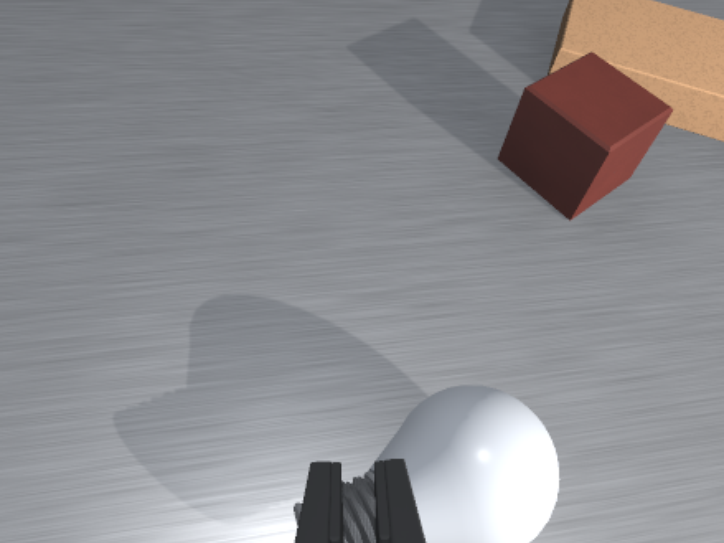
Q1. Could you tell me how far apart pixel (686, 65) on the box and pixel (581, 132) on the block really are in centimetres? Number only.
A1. 12.1

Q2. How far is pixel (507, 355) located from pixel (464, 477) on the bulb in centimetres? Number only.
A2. 9.1

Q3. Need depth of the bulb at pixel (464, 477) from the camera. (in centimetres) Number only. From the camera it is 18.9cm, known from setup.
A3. 18.9

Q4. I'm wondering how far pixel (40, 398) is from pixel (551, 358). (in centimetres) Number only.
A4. 20.1

